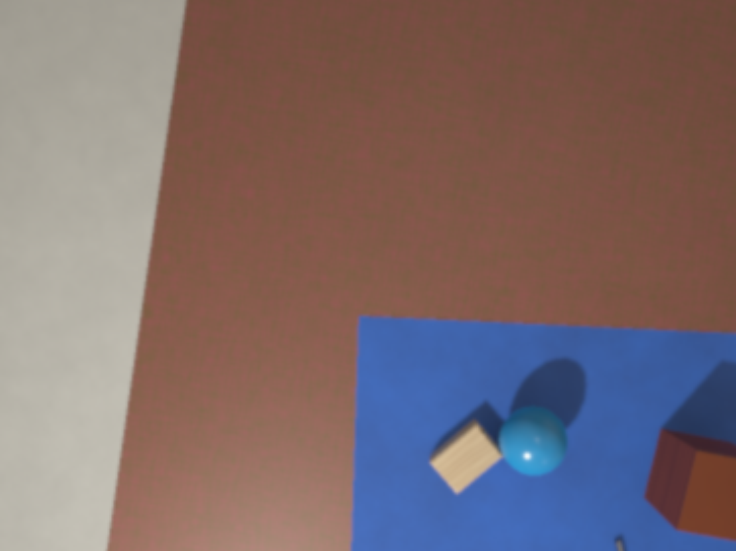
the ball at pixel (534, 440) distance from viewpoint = 33.4 cm
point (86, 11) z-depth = 113.6 cm
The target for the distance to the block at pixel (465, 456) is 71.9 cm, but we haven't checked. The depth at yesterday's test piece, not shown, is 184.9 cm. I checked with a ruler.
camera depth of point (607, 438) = 37.3 cm
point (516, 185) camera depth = 38.8 cm
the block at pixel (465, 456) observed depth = 36.9 cm
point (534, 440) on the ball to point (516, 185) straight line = 18.5 cm
